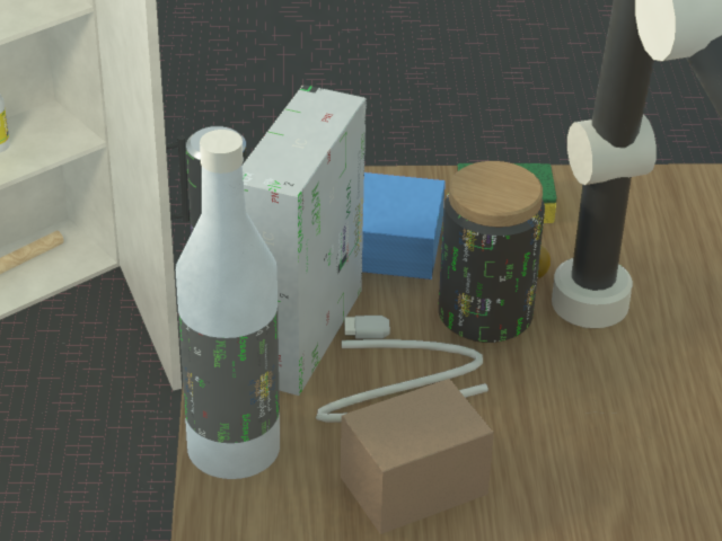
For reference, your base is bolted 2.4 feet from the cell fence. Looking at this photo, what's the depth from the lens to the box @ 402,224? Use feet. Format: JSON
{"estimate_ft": 5}
